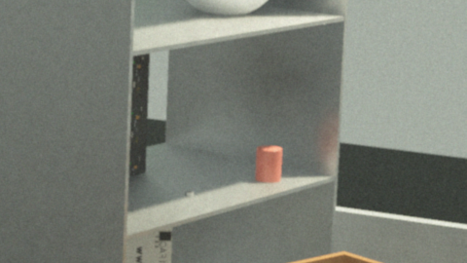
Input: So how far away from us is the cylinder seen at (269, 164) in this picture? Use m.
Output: 2.36 m
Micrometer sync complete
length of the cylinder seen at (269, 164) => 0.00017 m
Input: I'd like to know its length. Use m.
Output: That 0.00017 m doesn't fit this picture. I'd estimate 0.05 m.
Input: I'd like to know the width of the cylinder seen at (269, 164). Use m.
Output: 0.03 m
